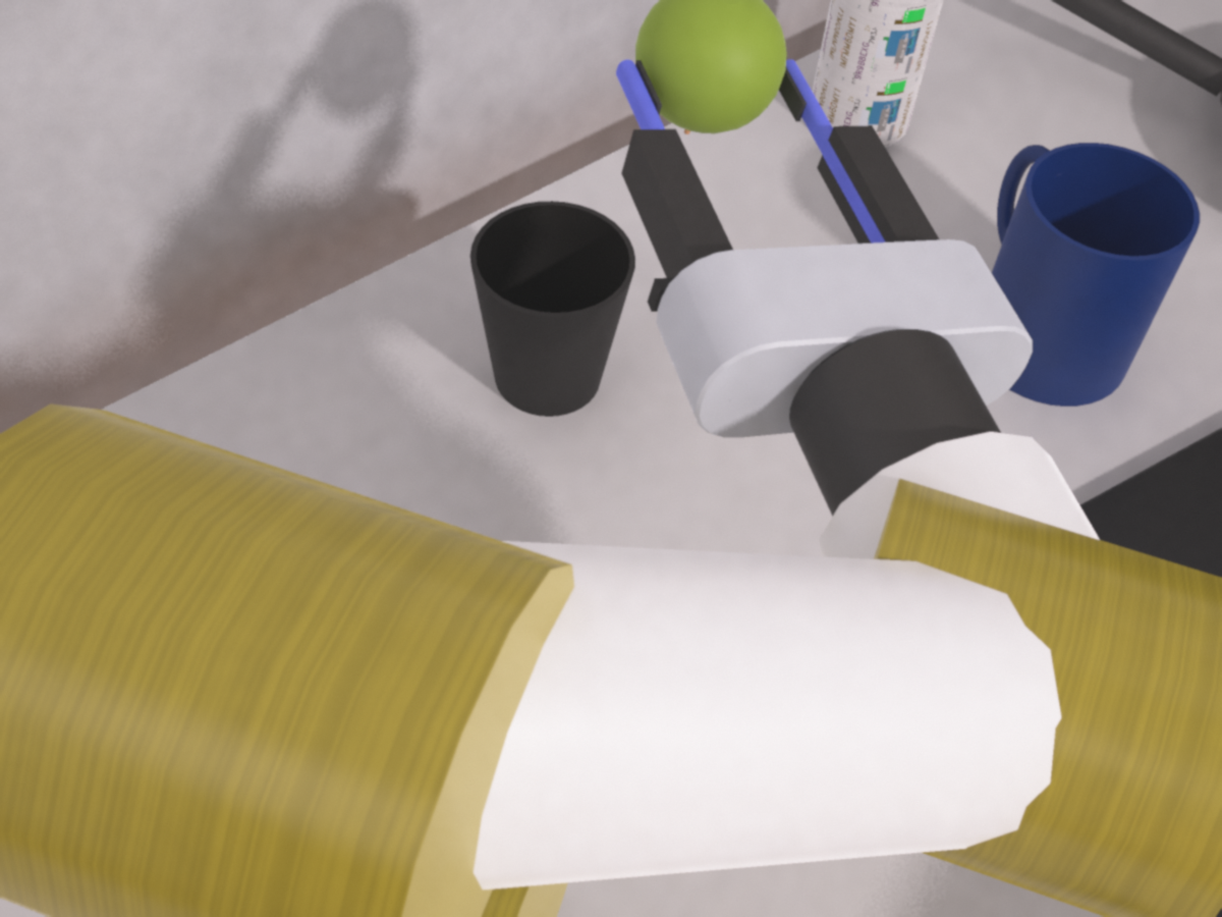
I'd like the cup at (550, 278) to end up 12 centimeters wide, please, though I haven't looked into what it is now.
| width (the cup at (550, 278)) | 8 centimeters |
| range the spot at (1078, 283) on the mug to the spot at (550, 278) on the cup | 28 centimeters |
